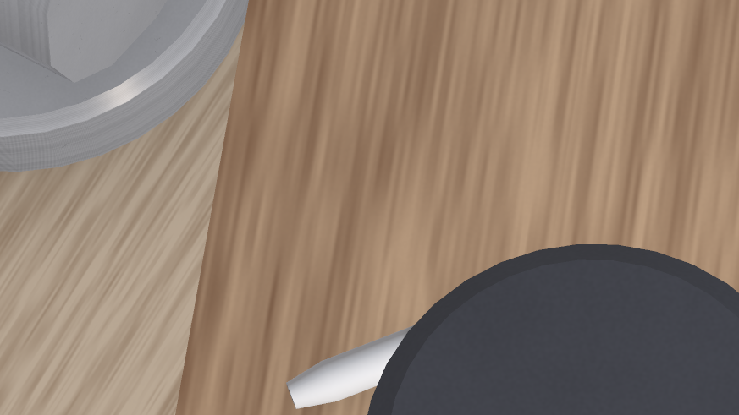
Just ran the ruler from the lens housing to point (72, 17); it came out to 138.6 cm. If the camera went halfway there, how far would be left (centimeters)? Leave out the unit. 69.3
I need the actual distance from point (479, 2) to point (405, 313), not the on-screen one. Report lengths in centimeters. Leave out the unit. 6.9
